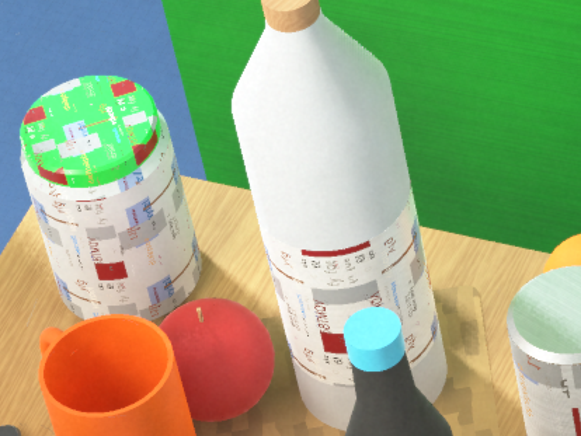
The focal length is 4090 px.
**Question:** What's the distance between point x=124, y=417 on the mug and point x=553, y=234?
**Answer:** I get 0.5 meters.

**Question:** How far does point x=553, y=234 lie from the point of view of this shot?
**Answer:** 2.69 meters, roughly.

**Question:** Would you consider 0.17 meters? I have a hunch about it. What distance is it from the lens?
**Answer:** 2.69 meters.

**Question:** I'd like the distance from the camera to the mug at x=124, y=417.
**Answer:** Depth: 2.28 meters.

